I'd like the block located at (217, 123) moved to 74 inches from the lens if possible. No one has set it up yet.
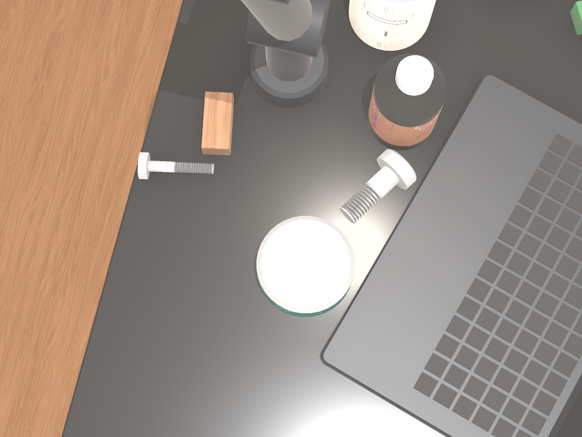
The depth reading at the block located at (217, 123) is 41 inches.
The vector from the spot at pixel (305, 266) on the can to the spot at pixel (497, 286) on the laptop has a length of 7 inches.
